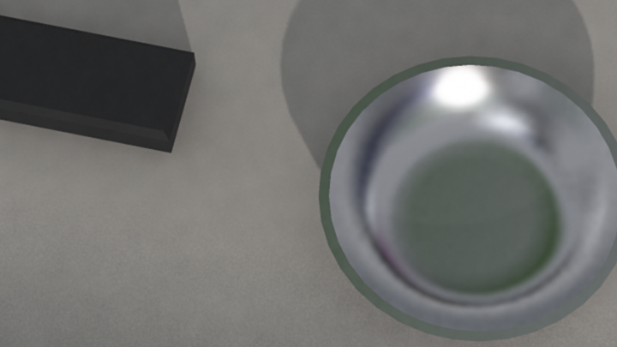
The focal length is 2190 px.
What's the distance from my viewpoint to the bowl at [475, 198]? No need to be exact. 25 in
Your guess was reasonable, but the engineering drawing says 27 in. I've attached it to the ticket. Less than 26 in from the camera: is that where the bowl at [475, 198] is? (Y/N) N
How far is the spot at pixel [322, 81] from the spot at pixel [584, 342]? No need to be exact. 5 in
